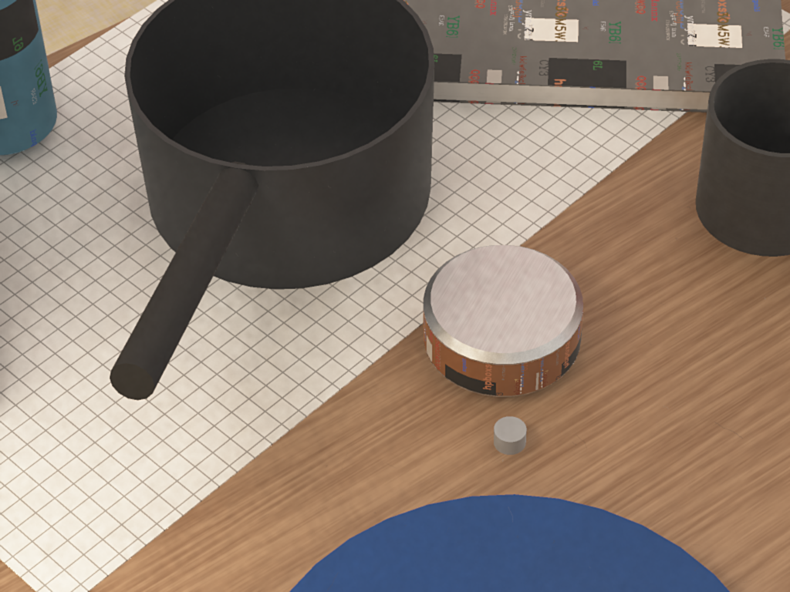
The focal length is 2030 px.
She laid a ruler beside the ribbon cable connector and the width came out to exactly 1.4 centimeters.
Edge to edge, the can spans 8.3 centimeters.
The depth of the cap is 104.5 centimeters.
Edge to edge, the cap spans 1.6 centimeters.
